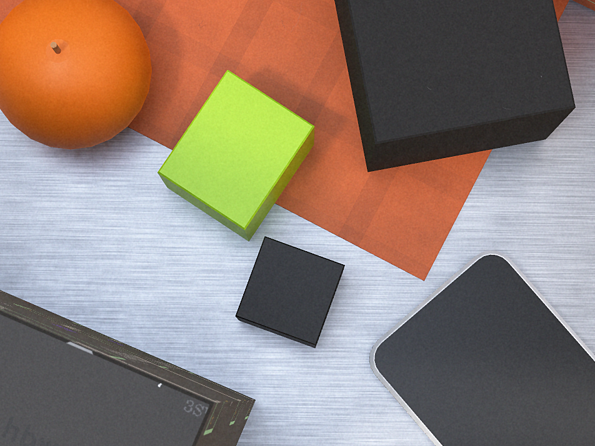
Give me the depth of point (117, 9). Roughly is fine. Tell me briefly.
60 cm or so.
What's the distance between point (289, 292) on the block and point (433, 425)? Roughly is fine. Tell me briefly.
Close to 9 cm.
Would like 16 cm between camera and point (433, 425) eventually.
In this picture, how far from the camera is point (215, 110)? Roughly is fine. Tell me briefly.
59 cm or so.
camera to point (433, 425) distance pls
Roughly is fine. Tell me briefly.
It's roughly 62 cm from the lens.
